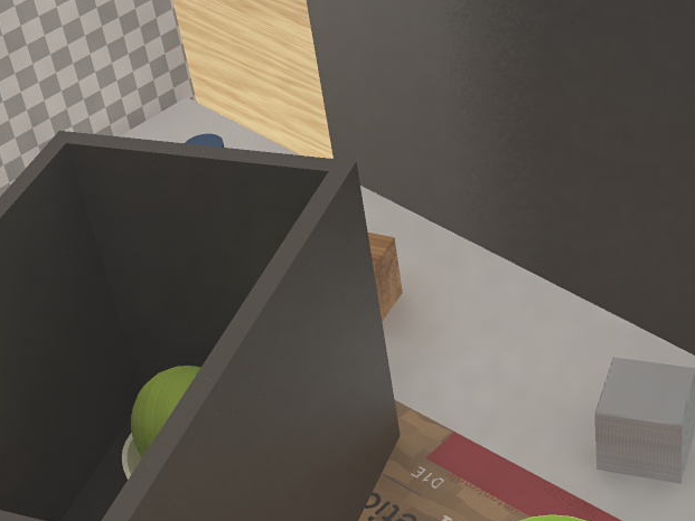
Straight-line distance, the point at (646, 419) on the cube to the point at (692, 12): 33.4 centimeters.
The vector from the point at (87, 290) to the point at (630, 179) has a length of 48.6 centimeters.
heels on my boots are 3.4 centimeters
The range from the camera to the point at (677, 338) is 124.9 centimeters.
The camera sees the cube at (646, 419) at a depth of 86.5 centimeters.
